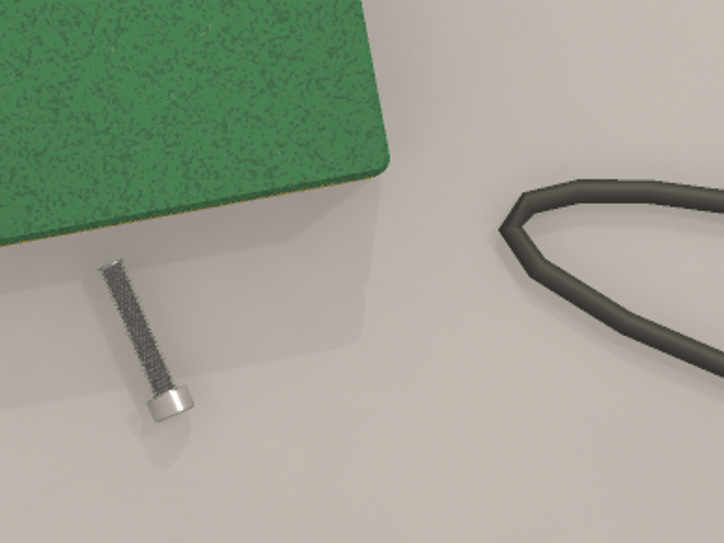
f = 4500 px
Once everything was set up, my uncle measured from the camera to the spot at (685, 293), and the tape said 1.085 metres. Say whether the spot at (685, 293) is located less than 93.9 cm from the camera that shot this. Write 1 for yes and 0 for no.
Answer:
0
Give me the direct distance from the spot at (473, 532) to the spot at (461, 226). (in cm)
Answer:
7.4
